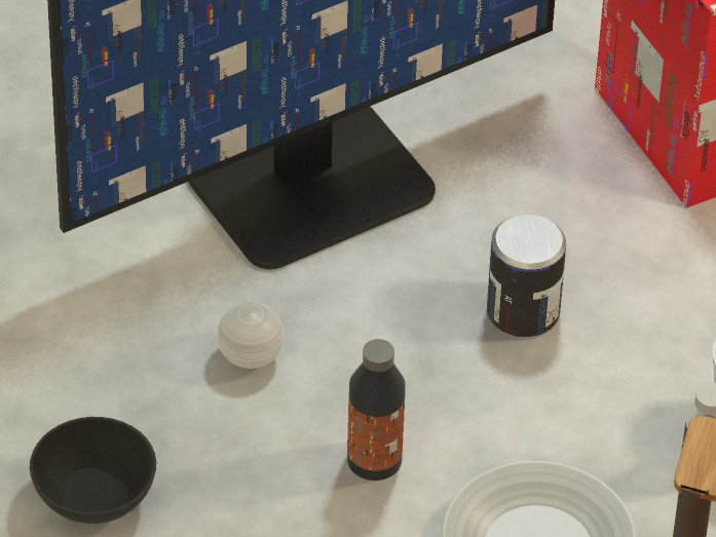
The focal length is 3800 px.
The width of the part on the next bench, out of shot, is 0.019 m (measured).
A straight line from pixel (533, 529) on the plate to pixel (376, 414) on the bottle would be 0.19 m long.
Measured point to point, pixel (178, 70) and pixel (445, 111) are 0.42 m apart.
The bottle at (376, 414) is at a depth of 3.62 m.
